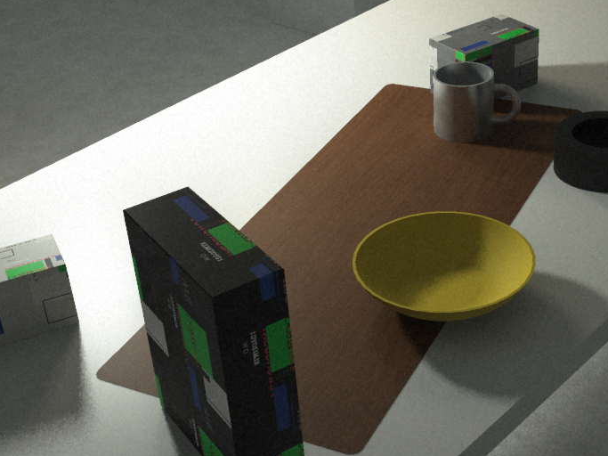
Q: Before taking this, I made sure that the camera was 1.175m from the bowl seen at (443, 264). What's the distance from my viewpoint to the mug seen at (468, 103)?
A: about 1.383m
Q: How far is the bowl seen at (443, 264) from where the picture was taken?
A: 1.175m
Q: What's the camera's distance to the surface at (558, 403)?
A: about 2.033m
